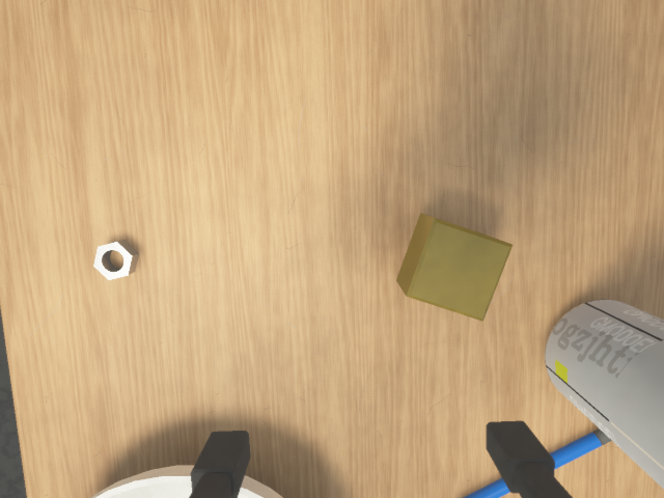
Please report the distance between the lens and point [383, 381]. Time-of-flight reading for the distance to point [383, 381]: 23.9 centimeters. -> 23.9 centimeters
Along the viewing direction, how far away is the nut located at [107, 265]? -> about 22.6 centimeters
